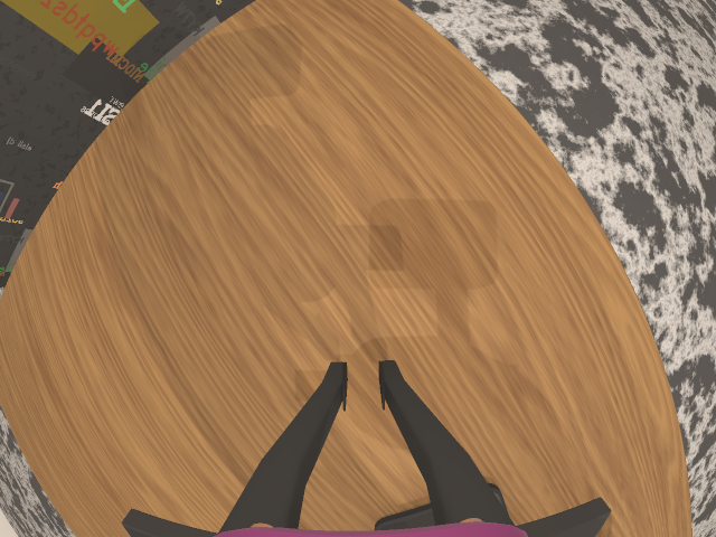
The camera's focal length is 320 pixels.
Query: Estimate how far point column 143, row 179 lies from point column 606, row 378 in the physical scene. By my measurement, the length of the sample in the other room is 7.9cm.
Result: Between point column 606, row 378 and point column 143, row 179, the distance is 30cm.
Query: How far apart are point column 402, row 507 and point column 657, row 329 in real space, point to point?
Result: The Euclidean distance from point column 402, row 507 to point column 657, row 329 measures 107cm.
